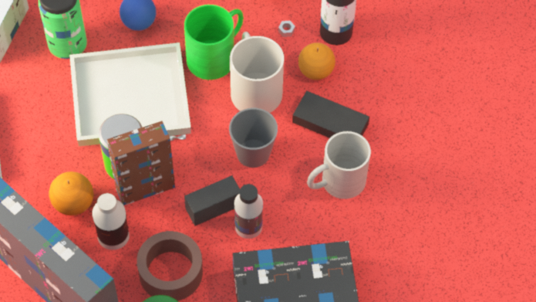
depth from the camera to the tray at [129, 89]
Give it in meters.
2.39
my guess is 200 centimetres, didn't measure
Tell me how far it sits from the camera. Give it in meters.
2.39
